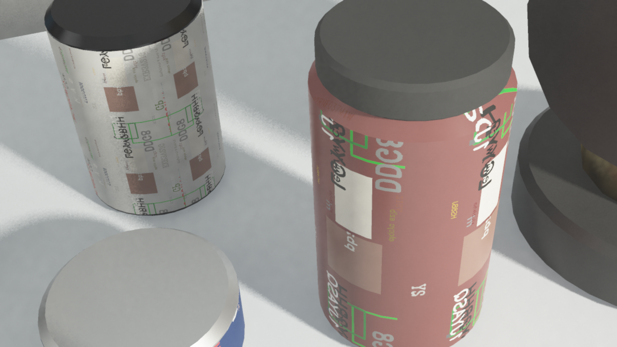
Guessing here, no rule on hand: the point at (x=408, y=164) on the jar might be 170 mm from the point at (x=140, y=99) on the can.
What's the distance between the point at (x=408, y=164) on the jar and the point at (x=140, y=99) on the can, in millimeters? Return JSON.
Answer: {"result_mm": 152}
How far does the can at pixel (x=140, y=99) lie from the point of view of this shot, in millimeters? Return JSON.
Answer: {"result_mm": 367}
